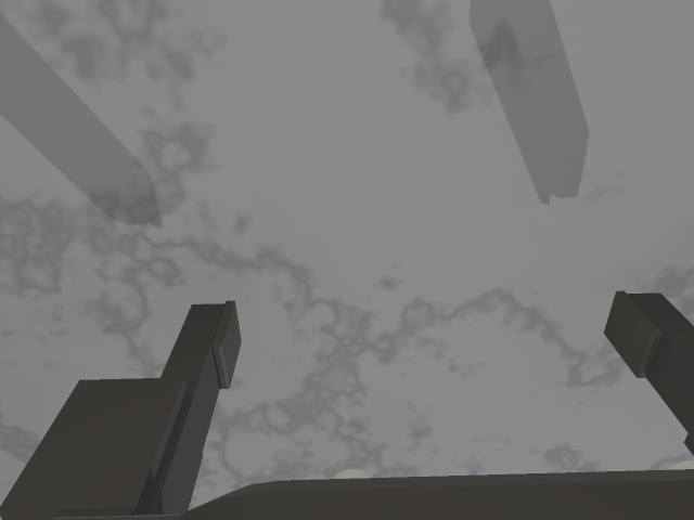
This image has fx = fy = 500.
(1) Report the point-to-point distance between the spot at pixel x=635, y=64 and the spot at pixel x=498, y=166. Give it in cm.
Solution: 3.1 centimetres
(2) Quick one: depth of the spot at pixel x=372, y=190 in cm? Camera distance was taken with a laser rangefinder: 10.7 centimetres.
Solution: 10.7 centimetres
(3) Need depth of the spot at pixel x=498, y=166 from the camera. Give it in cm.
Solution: 10.5 centimetres
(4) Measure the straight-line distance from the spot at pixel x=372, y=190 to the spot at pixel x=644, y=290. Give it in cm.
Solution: 7.2 centimetres
